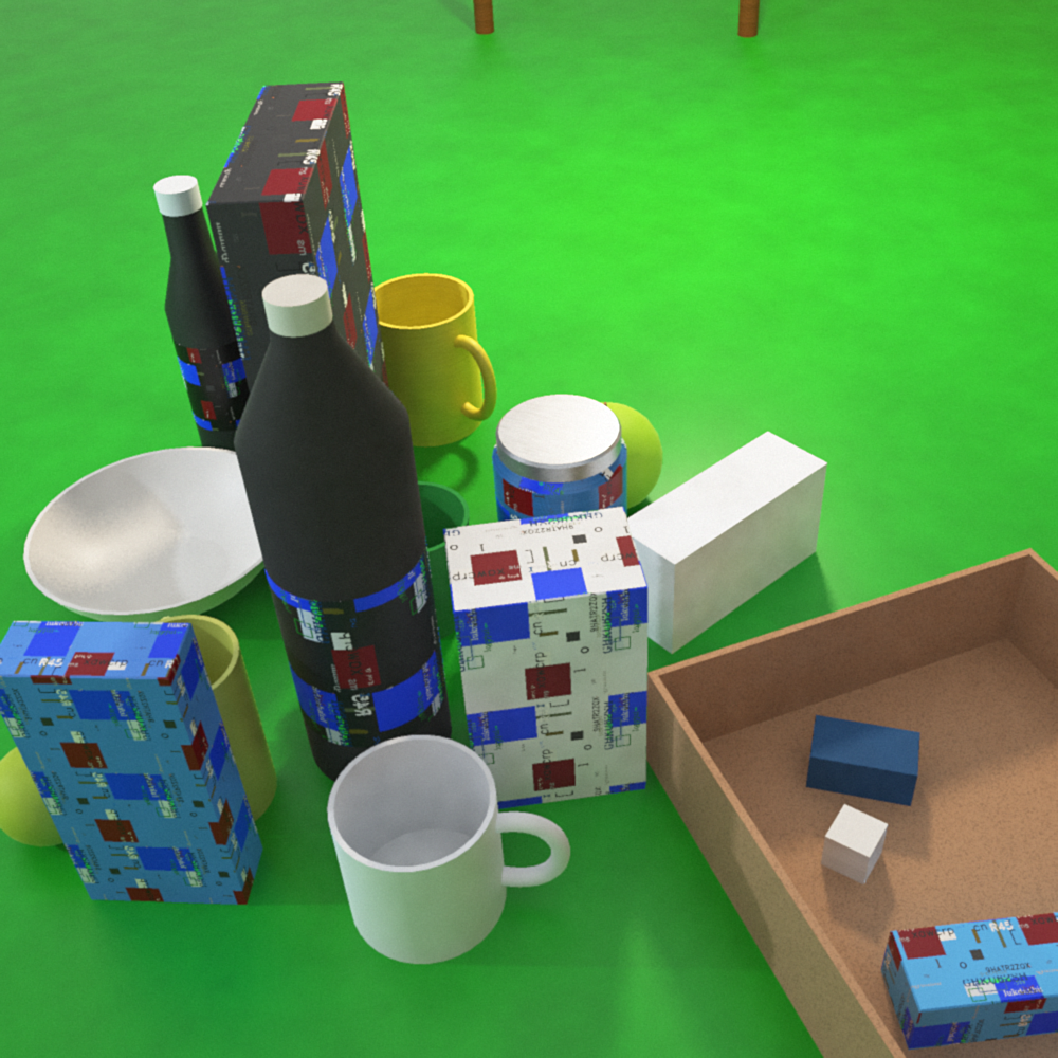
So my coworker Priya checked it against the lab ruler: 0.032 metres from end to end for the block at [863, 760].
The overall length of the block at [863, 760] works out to 0.032 metres.
